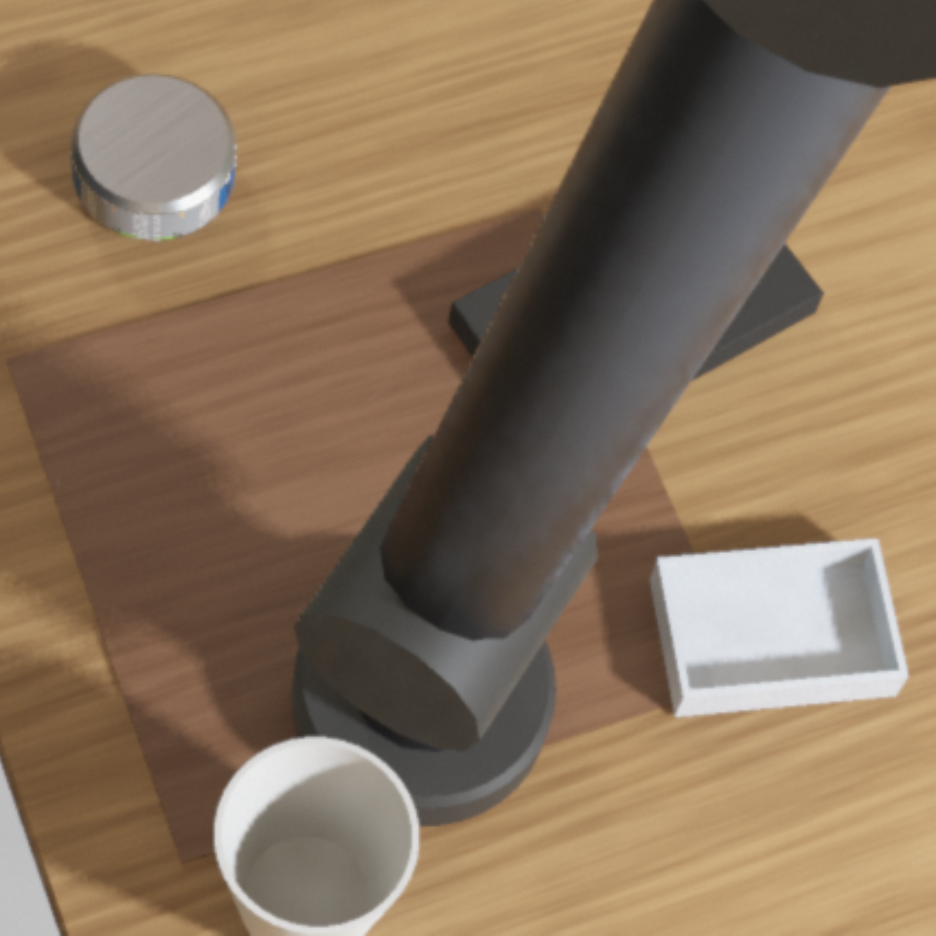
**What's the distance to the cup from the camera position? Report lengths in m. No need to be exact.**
1.4 meters

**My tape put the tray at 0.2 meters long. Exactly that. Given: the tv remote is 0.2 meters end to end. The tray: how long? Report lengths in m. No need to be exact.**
0.2 meters

